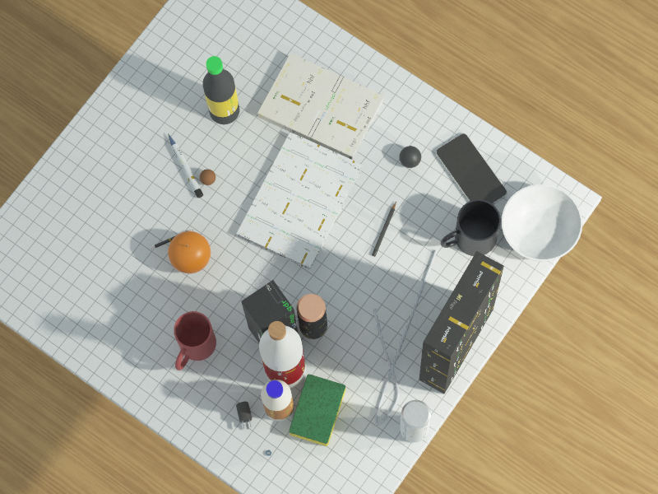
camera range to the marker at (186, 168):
11.1 ft
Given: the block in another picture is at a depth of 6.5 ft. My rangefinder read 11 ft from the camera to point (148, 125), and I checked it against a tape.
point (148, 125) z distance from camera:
11 ft
